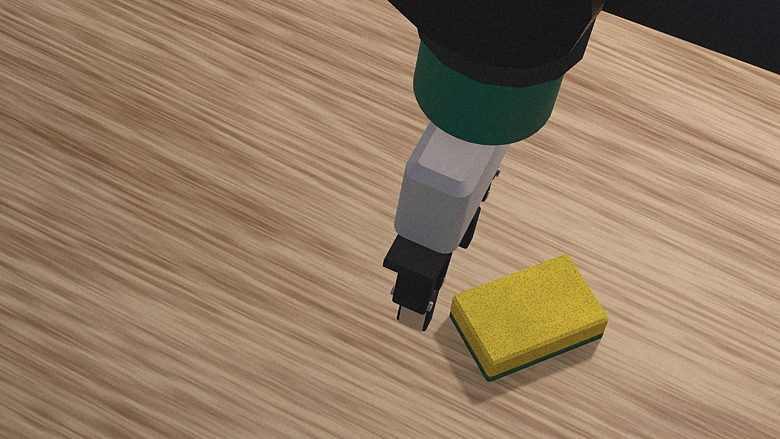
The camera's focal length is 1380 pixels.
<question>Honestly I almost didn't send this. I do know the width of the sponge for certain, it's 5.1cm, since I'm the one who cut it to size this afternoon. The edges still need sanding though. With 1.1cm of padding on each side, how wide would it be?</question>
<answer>7.3cm.</answer>
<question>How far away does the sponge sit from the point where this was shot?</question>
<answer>About 75.5cm.</answer>
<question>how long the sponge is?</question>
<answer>About 7.6cm.</answer>
